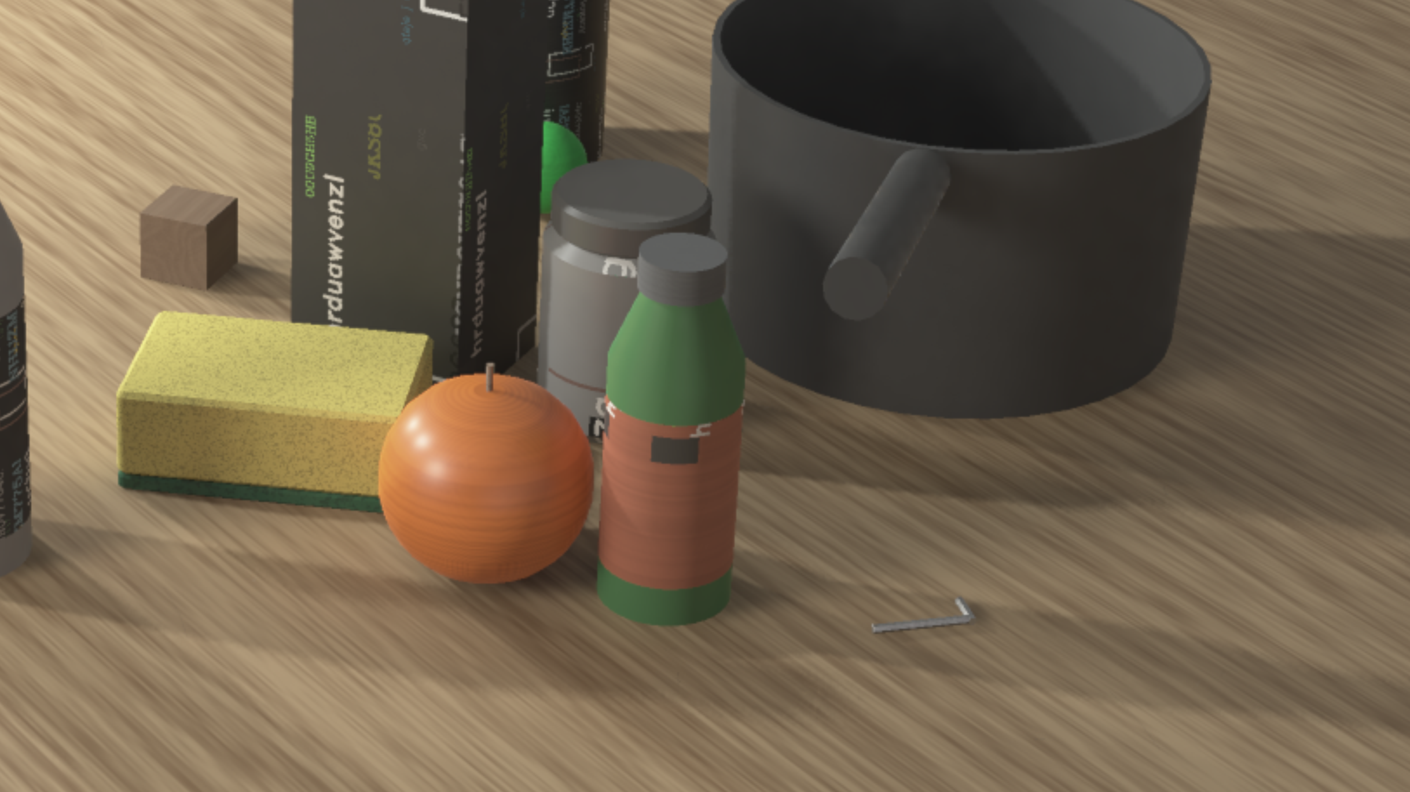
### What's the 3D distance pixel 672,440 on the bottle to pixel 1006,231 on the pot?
8 inches

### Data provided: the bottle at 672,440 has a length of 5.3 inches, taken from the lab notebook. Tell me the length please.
5.3 inches

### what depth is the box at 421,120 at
49.8 inches

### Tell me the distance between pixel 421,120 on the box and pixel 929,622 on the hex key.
10.2 inches

